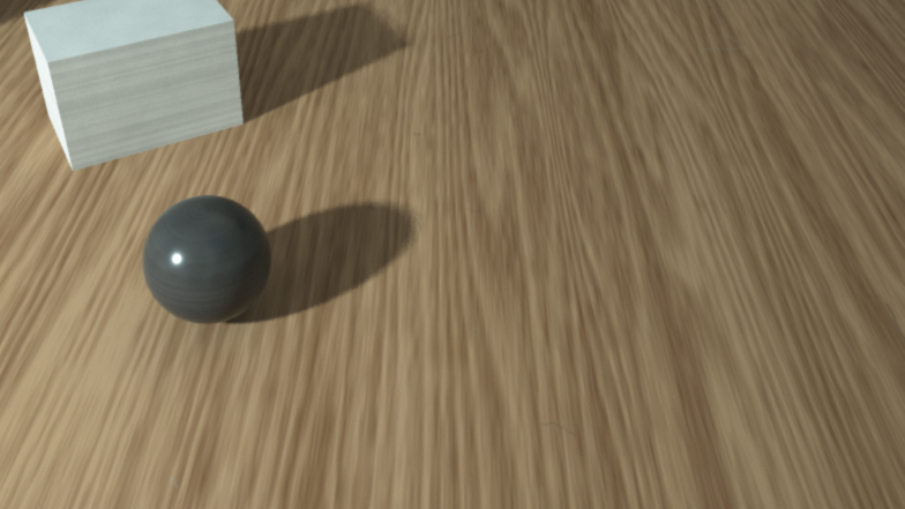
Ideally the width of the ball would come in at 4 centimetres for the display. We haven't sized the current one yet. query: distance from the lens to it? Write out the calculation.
Actual span: about 3.8 cm
Endpoints: (142, 259), (271, 259)
Span in the image = 271 - 142 = 129 px
Focal length: about 890 px
Depth = focal length * actual span / span in the image = 890 * 3.8 / 129 = 26.2 cm
